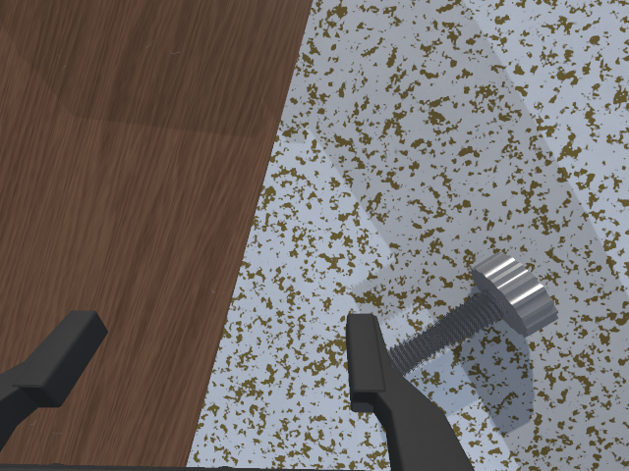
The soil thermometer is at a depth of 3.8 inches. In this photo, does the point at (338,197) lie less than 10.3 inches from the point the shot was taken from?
yes
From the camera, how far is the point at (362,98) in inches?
approx. 7.1 inches
